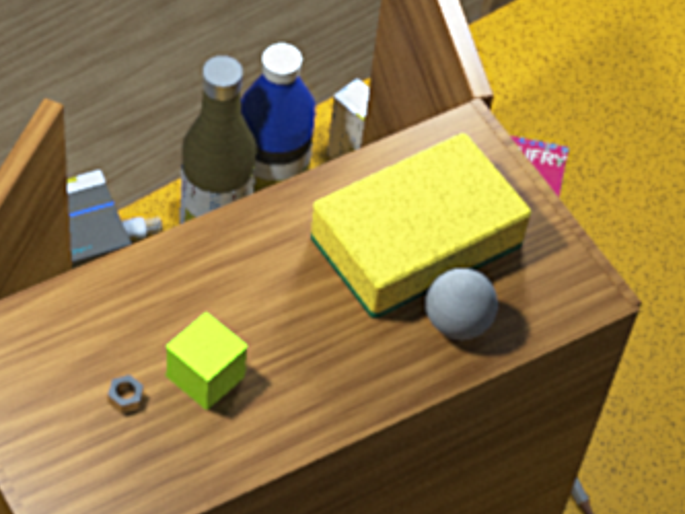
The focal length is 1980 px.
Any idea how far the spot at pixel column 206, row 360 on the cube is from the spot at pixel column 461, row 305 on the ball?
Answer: 0.16 m
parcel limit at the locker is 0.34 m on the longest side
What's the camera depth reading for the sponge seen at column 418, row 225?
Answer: 1.22 m
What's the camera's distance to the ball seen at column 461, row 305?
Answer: 1.19 m
